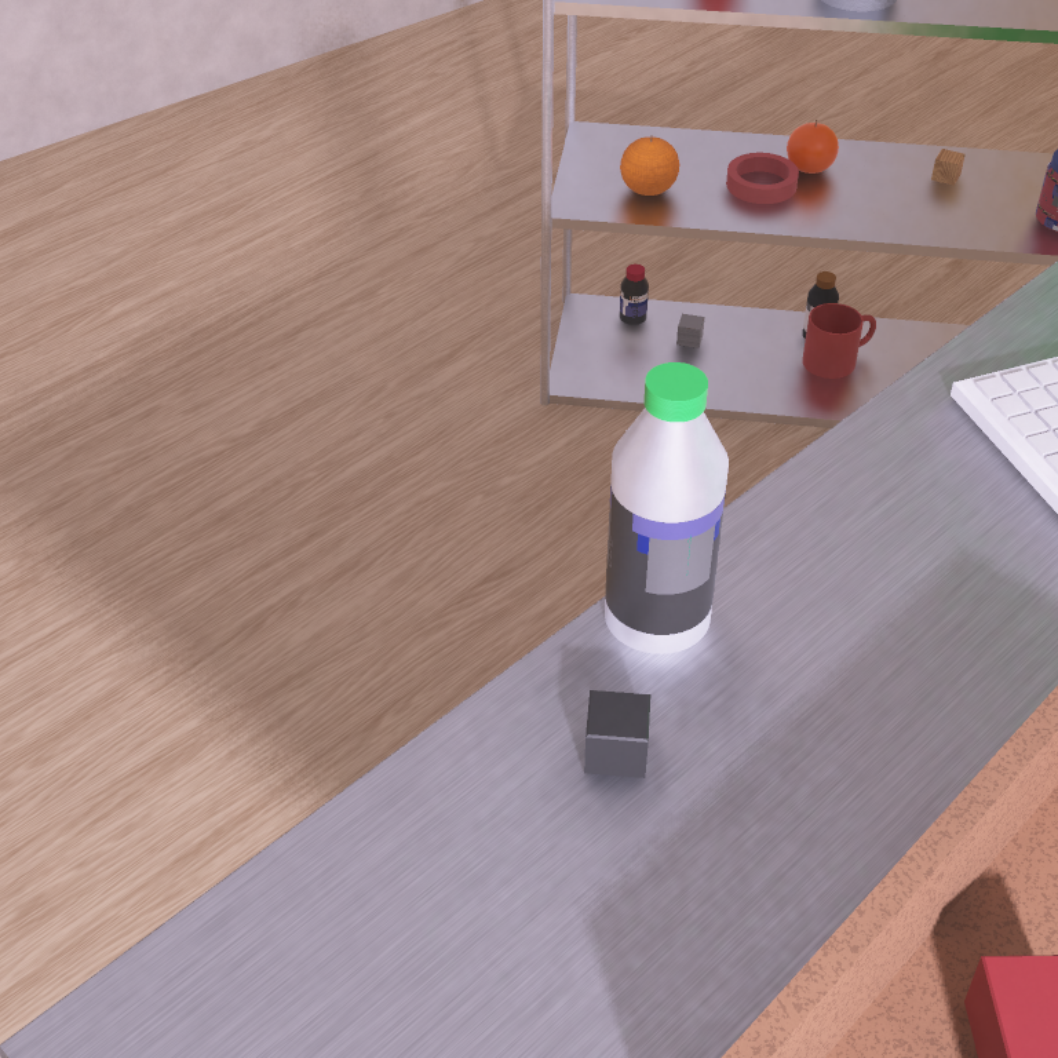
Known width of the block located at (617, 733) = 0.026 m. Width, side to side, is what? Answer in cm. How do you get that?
Real size = 2.6 cm (your figure)
No estimate is needed, so the answer is 2.6 cm.
